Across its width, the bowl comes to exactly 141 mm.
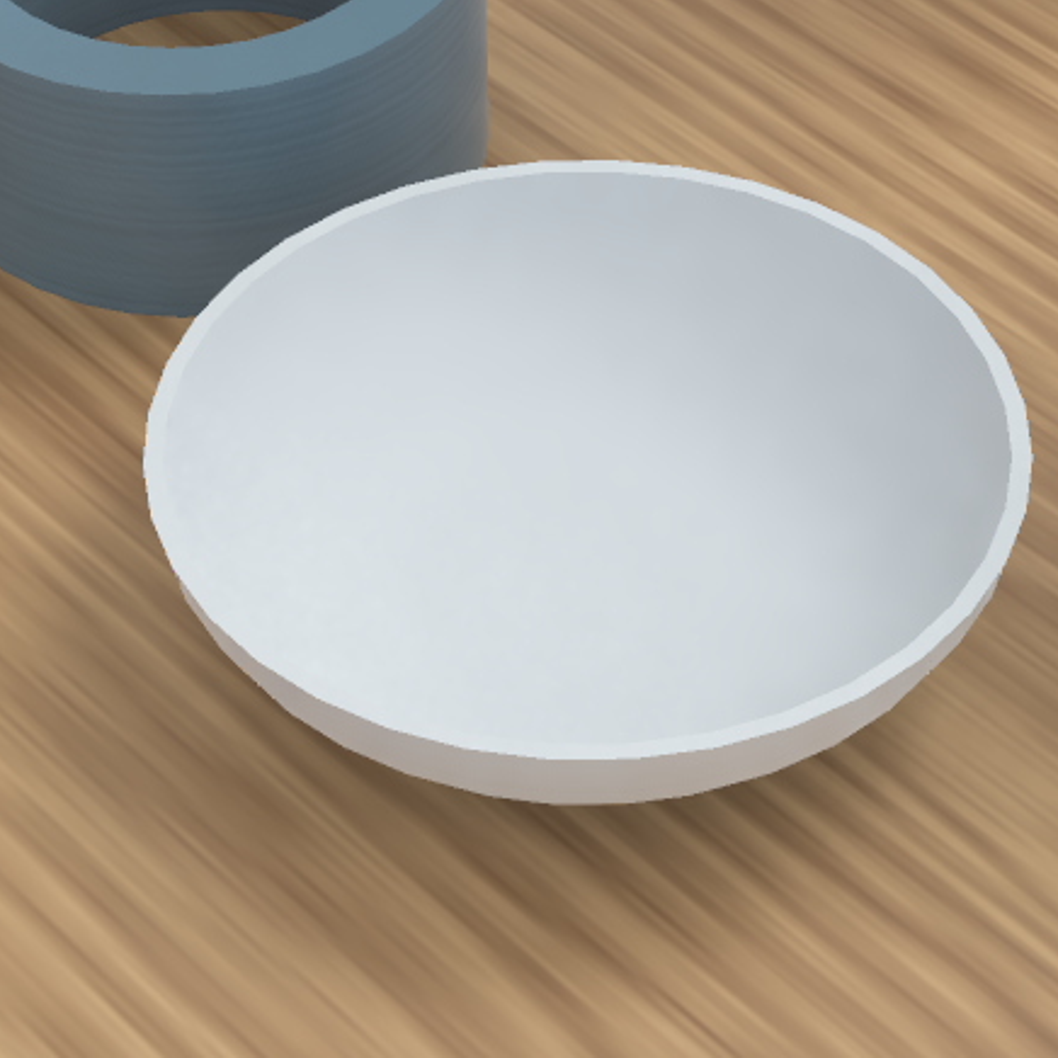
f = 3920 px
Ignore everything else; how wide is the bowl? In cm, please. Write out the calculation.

True size ≈ 14.1 cm, as given
So the width is 14.1 cm.
